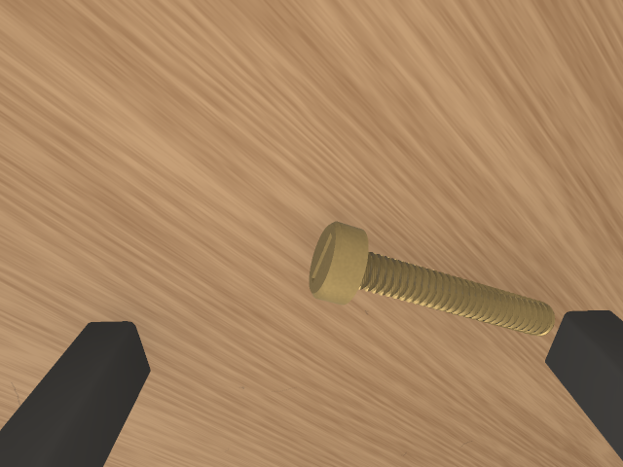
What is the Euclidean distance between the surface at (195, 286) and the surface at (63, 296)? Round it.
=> 3 cm
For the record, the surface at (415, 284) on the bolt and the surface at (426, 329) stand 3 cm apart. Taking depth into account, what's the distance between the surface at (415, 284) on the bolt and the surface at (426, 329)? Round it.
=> 3 cm
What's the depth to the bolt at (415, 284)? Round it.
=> 8 cm
